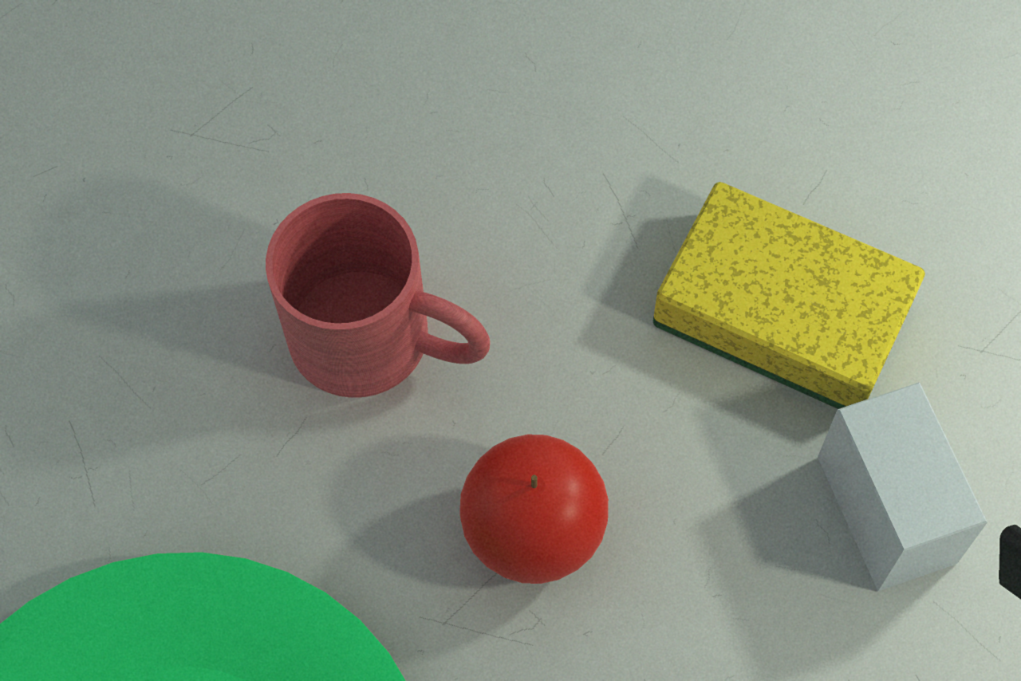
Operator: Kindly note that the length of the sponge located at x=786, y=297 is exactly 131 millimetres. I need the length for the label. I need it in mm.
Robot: 131 millimetres.
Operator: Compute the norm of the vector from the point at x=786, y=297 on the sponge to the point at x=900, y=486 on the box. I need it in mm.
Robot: 138 millimetres.
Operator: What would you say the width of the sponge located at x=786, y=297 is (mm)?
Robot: 93 millimetres.
